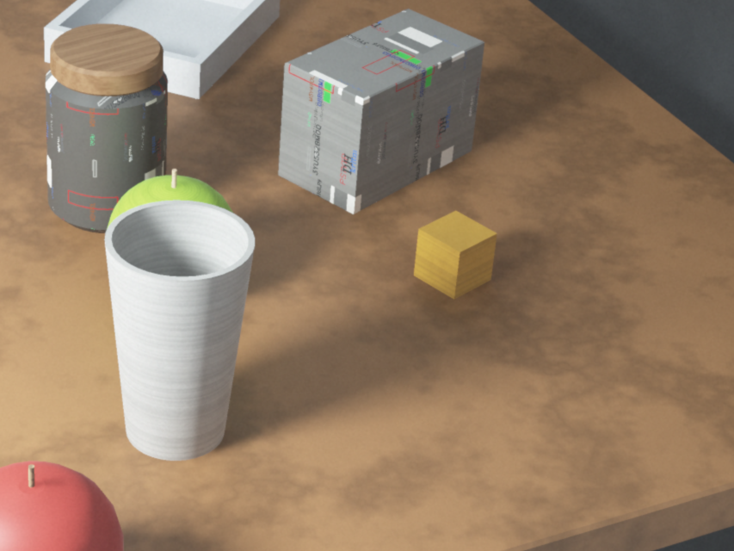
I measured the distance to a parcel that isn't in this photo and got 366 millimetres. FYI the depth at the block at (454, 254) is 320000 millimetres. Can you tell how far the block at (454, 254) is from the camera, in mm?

I think there's been a mix-up: it looks like 1031 millimetres, not 320000 millimetres.

